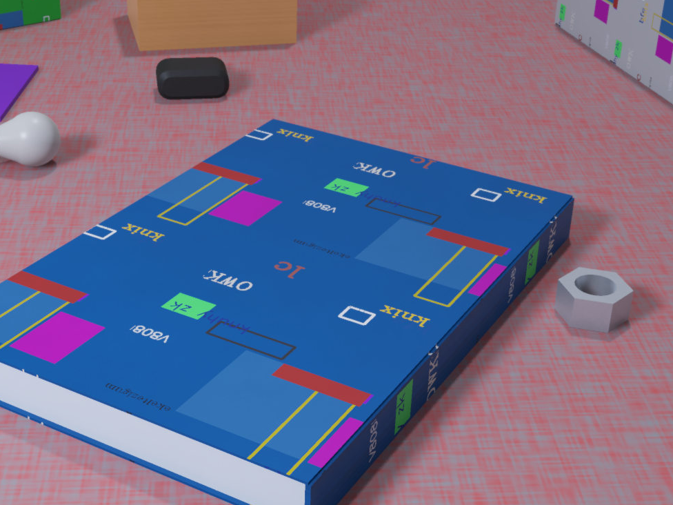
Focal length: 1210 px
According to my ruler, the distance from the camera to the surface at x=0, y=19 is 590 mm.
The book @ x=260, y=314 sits 340 mm from the camera.
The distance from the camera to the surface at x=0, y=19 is 590 mm.
